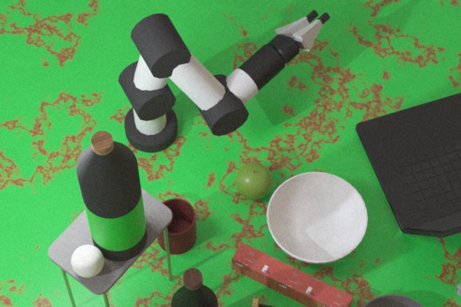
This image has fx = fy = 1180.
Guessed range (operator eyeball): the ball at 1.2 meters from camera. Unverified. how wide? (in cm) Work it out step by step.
Depth: about 182.9 cm
Opposite edges: (75, 272), (99, 249)
Size in the image = sqrt((99 - 75)^2 + (272 - 249)^2) = 33 px
Real size = depth * size in the image / focal length = 182.9 * 33 / 1180 = 5.1 cm
